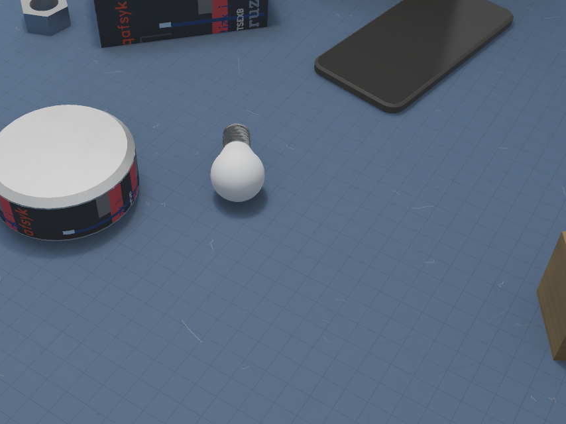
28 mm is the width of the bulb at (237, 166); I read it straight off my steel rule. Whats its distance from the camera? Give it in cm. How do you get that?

Real size ≈ 2.8 cm (given)
Edges: (210, 173), (256, 155)
Size in pixels = √((256 − 210)² + (173 − 155)²) = 49 px
Focal length ≈ 820 px
Distance = focal length × real size / size in pixels = 820 × 2.8 / 49 = 46.9 cm
